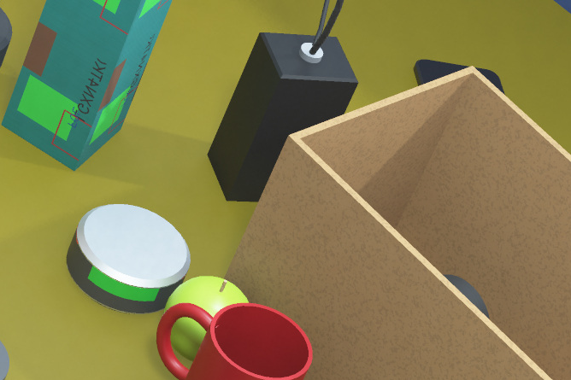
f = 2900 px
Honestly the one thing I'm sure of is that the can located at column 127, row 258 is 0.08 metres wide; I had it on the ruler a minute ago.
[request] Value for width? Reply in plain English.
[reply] Edge to edge, the can located at column 127, row 258 spans 0.08 metres.
